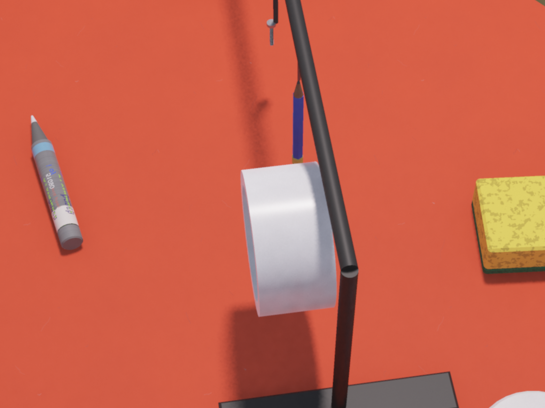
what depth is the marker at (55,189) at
94.6 centimeters or so.
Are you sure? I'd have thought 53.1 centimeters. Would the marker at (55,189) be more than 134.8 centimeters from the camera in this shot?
no
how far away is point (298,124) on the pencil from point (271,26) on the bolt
Around 11.1 centimeters.
